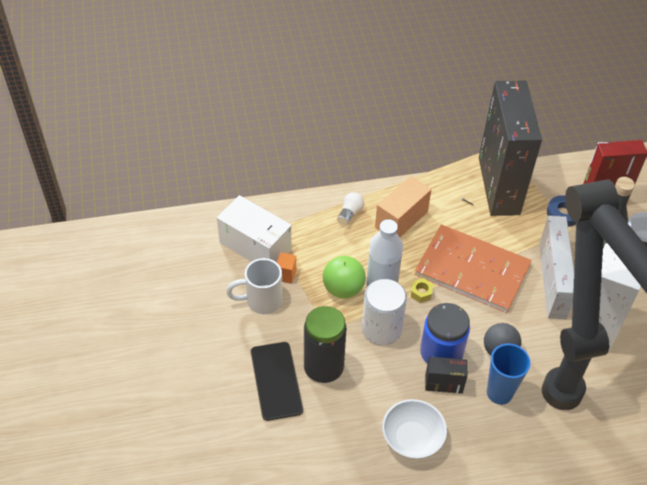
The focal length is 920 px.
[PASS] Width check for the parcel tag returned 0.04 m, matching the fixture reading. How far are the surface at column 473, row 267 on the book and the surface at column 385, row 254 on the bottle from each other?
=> Just about 0.22 m.
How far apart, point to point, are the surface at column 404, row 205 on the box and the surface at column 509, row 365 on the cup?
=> Somewhere around 0.38 m.
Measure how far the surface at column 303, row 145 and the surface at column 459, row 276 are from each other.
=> I'd say 1.59 m.
